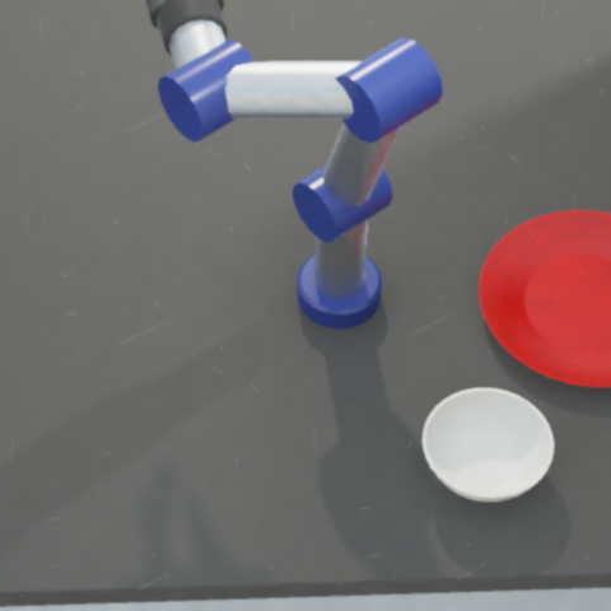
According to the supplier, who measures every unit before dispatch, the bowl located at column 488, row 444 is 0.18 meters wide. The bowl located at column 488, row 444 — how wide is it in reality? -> 0.18 meters
